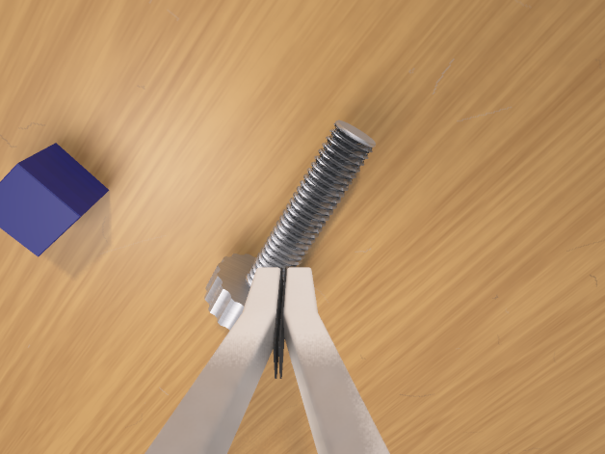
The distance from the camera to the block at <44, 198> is 180 mm.
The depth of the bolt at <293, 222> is 186 mm.
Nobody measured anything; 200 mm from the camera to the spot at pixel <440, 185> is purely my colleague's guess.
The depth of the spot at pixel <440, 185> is 211 mm.
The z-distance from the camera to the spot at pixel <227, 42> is 182 mm.
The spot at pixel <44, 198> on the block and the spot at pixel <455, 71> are 184 mm apart.
